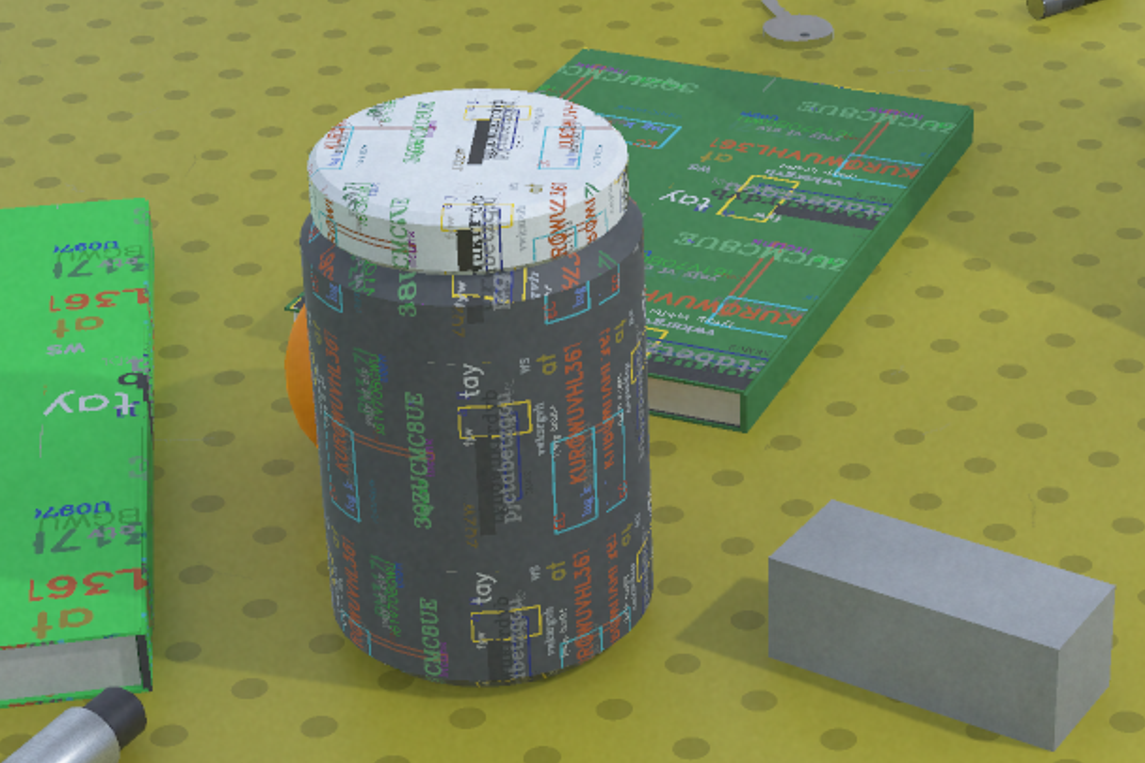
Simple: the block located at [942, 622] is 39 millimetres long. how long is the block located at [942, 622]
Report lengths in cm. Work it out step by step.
Real size ≈ 3.9 cm, as given
So the length is 3.9 cm.
